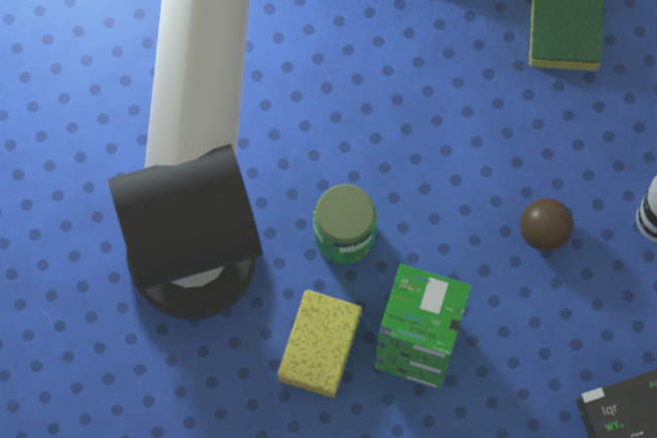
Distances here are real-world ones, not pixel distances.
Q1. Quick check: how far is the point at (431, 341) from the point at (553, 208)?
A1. 0.8 feet

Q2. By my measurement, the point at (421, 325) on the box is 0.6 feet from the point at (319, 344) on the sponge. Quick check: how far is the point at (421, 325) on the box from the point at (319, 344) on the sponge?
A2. 0.6 feet

